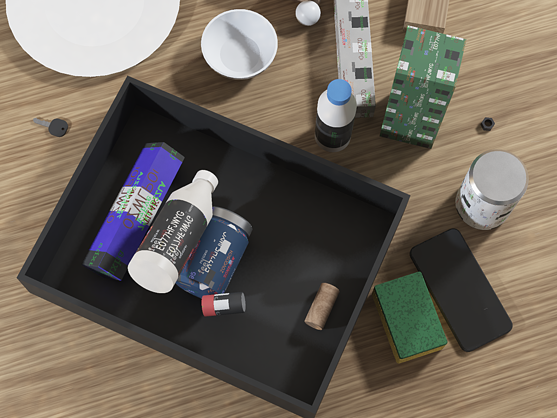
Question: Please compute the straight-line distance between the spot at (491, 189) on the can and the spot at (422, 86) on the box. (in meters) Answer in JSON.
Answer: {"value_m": 0.16}

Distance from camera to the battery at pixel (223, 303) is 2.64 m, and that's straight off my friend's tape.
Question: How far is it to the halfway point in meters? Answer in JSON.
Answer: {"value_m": 1.32}

